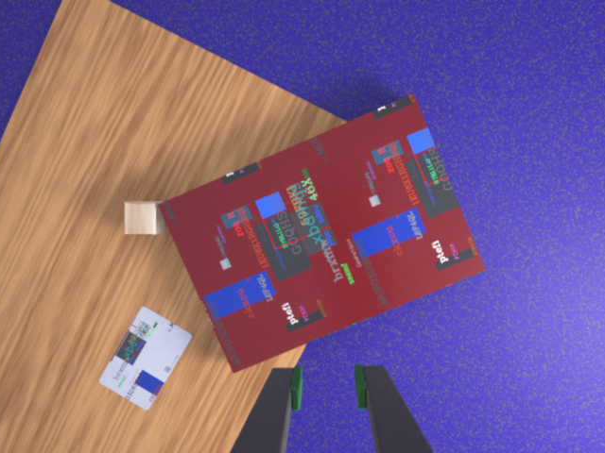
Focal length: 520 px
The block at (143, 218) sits 455 millimeters from the camera.
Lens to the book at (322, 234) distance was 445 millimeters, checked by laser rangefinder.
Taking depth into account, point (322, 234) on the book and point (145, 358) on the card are 207 millimeters apart.
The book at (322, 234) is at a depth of 445 millimeters.
